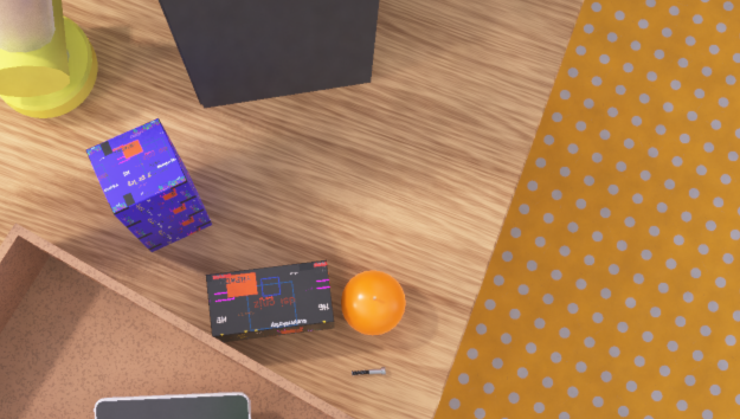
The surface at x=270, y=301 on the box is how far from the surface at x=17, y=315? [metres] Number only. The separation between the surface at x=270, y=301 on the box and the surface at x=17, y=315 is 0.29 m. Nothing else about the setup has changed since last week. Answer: 0.29
